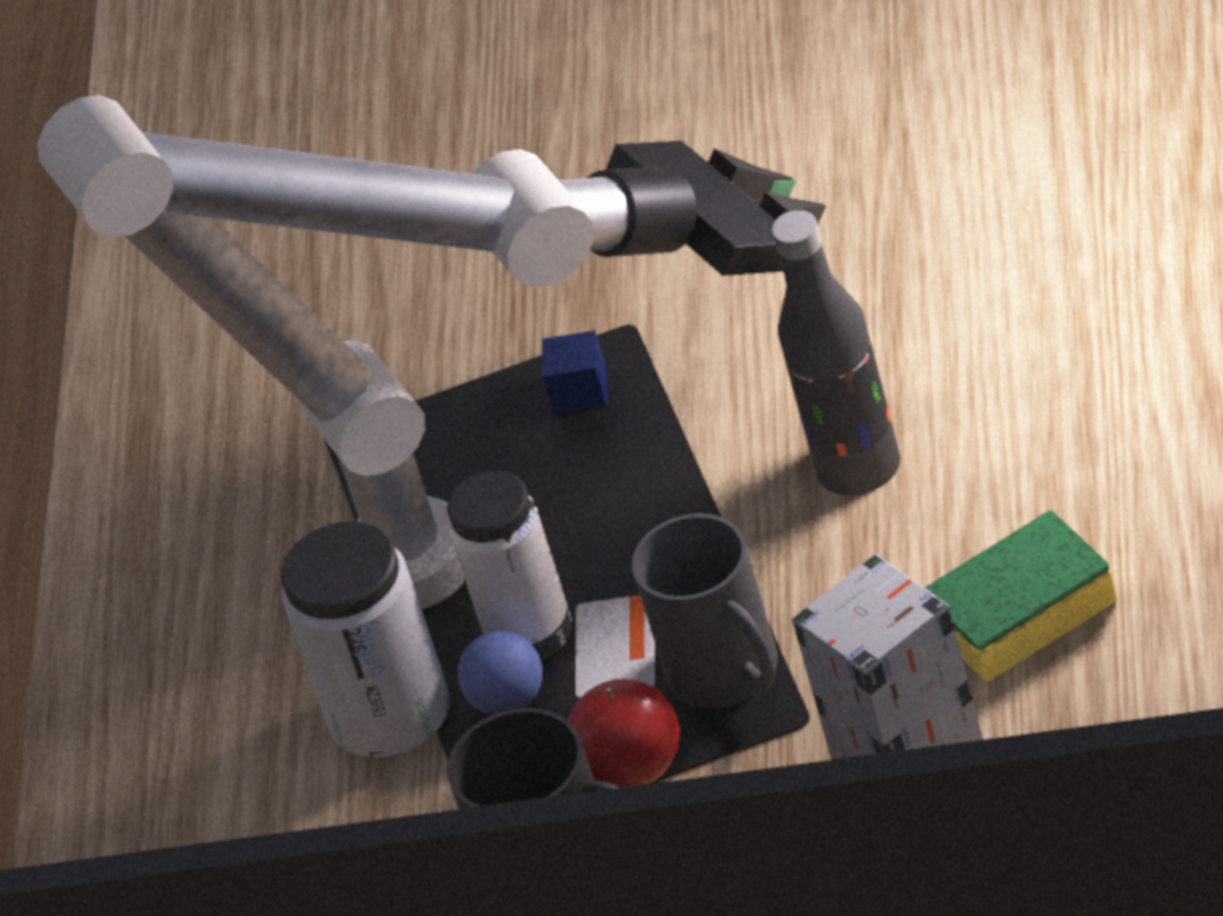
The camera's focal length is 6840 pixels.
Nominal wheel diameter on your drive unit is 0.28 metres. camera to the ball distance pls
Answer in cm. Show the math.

True span ≈ 5.5 cm
Endpoints: (460, 680), (539, 663)
Apparent span = sqrt((539 - 460)^2 + (680 - 663)^2) = 81 px
Depth = focal length * true span / apparent span = 6840 * 5.5 / 81 = 464.4 cm
